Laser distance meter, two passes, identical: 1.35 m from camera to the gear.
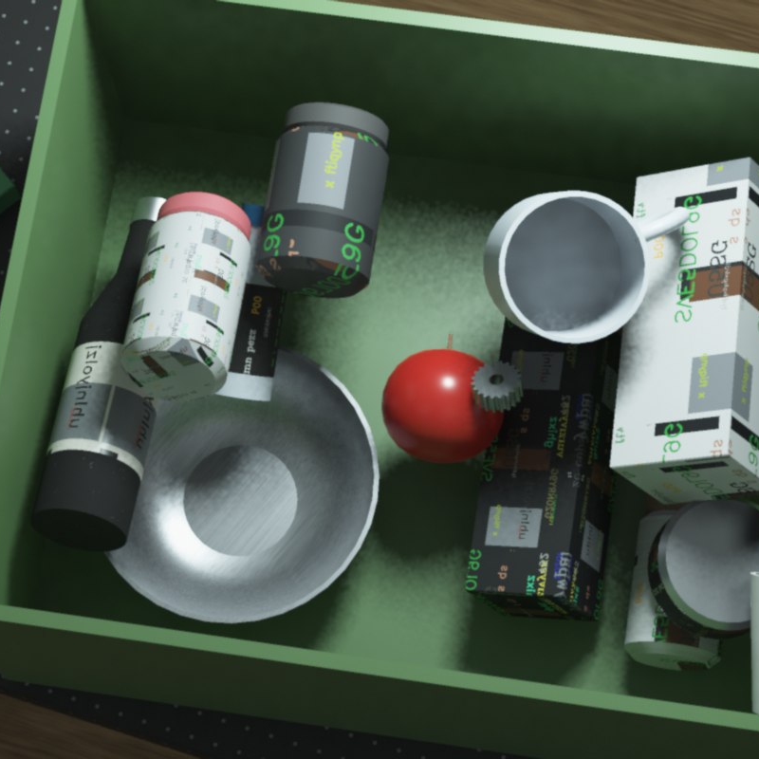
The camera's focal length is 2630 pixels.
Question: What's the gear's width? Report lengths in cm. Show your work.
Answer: Distance from the camera = 135.0 cm (as stated)
Opposite edges: (473, 389), (522, 383)
Span in pixels = √((522 - 473)² + (389 - 383)²) = 49 px
Real span = distance from the camera · span in pixels / focal length = 135.0 · 49 / 2630 = 2.5 cm
